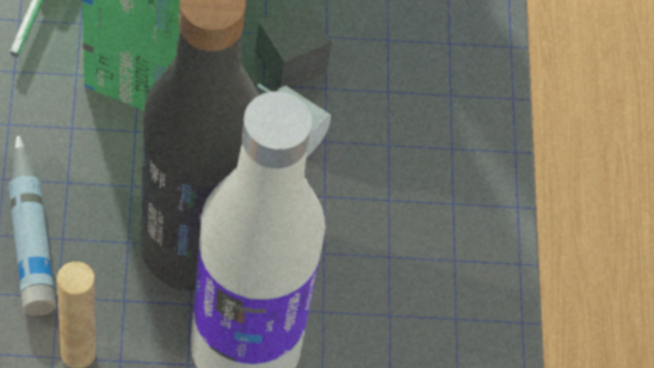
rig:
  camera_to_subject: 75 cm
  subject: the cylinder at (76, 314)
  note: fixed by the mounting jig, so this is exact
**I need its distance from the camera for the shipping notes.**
75 cm

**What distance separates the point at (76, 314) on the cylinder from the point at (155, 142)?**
7.6 cm

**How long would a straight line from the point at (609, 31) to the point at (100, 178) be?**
81.8 cm

